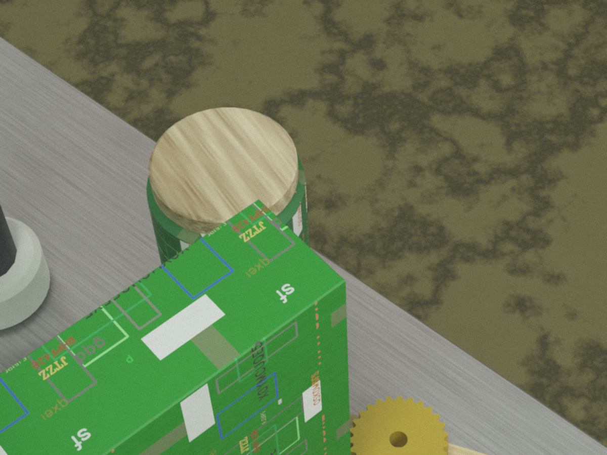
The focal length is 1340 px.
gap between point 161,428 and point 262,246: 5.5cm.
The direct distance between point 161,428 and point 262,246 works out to 5.5cm.
